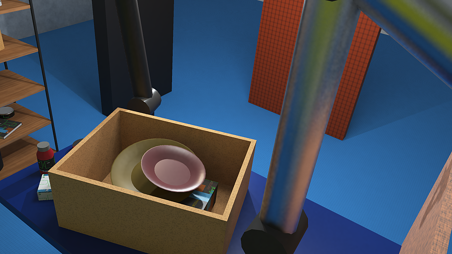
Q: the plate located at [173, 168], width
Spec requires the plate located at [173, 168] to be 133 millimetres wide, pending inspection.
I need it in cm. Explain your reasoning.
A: Distance from the camera ≈ 89.0 cm
Opposite edges: (141, 159), (205, 177)
Size in pixels = sqrt((205 - 141)^2 + (177 - 159)^2) = 66 px
Focal length ≈ 370 px
True size = distance from the camera * size in pixels / focal length = 89.0 * 66 / 370 = 15.9 cm
